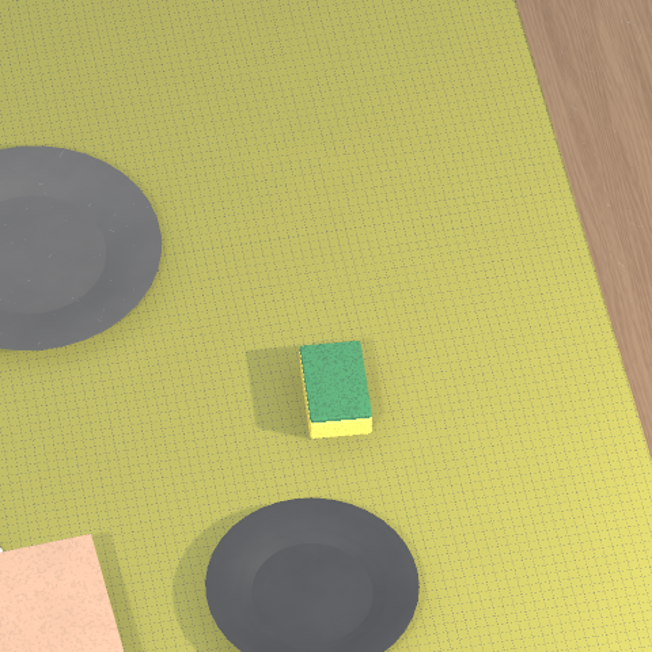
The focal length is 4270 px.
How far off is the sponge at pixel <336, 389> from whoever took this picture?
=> 3.95 metres
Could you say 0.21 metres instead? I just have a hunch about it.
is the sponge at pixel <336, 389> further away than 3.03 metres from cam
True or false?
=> true
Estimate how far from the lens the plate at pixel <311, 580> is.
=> 3.85 metres
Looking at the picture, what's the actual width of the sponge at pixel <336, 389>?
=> 0.06 metres
